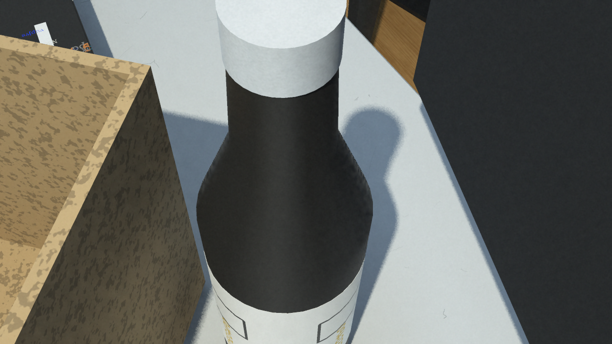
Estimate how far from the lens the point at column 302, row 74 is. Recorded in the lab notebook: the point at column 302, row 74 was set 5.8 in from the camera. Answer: It's 5.8 in away.
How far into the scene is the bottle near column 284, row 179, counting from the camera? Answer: 7.1 in.
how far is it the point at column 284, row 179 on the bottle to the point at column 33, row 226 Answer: I get 7.4 in.
